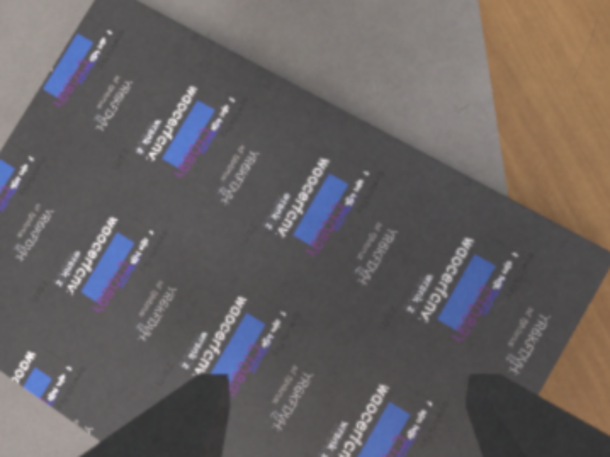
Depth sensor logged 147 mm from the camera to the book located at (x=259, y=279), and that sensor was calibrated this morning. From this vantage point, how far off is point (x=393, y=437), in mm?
It's 136 millimeters away.
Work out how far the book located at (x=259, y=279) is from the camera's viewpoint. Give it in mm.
147 millimeters, as you mentioned.
